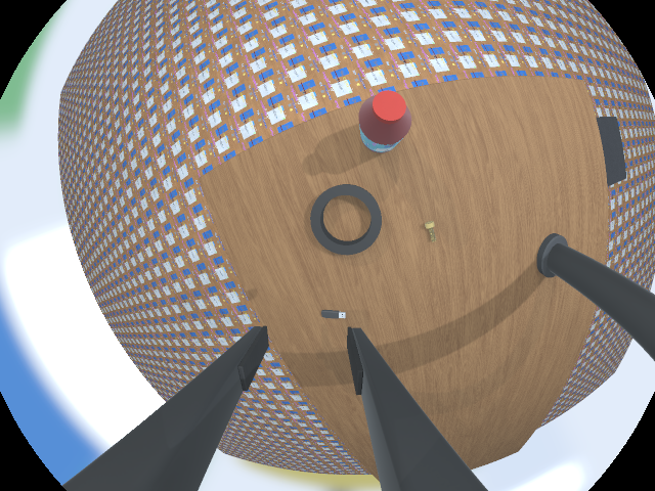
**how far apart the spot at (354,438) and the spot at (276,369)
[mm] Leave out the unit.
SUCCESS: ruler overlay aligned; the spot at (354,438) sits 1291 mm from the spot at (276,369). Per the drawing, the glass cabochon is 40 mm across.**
1291

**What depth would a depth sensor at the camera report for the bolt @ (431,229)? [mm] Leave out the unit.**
320

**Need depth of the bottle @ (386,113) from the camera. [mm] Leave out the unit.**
166

